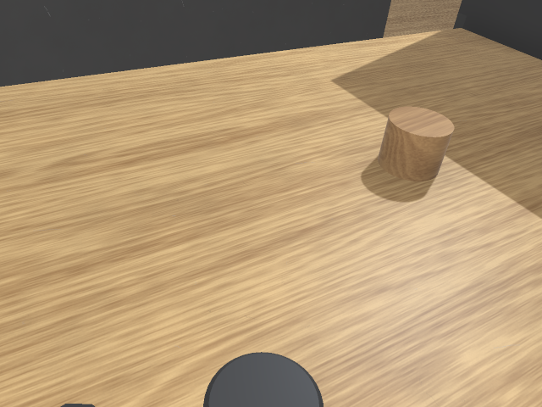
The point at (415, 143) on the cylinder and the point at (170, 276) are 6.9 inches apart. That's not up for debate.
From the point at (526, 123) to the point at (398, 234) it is 8.5 inches.
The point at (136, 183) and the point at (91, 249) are 2.4 inches apart.
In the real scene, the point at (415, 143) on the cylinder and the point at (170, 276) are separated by 6.9 inches, point to point.
